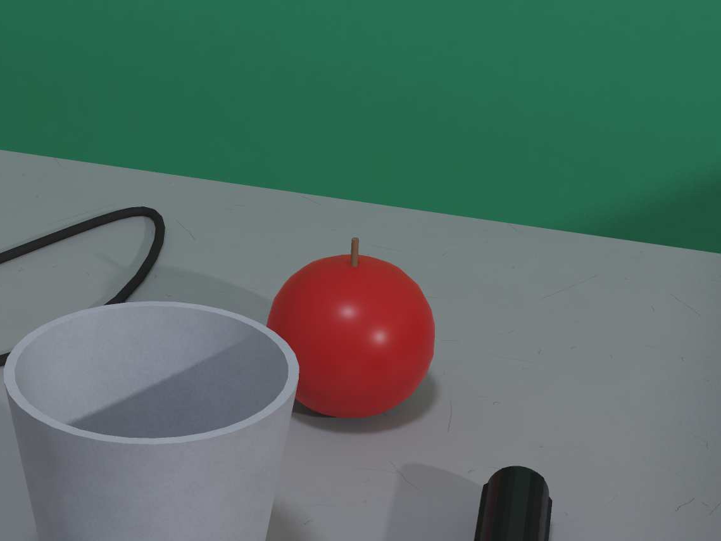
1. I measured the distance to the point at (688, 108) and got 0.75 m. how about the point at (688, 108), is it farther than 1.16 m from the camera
Nope
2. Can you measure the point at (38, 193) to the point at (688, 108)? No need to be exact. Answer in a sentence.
Taking depth into account, the point at (38, 193) and the point at (688, 108) are 0.26 m apart.
